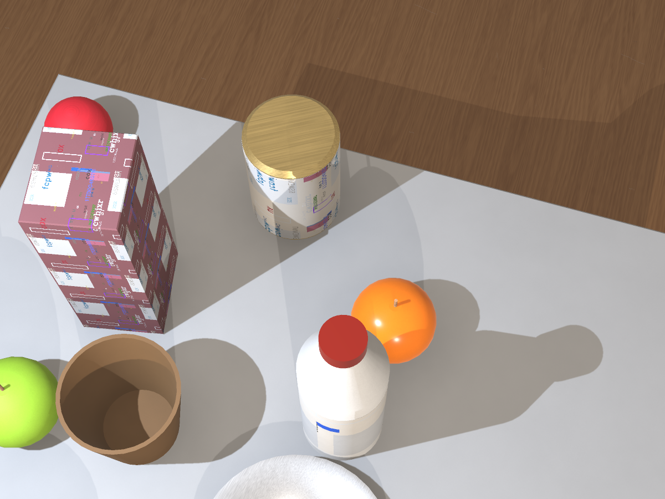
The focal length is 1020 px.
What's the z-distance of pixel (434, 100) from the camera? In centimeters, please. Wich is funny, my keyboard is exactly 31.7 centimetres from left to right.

167.2 centimetres

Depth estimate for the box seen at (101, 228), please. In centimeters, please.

64.2 centimetres

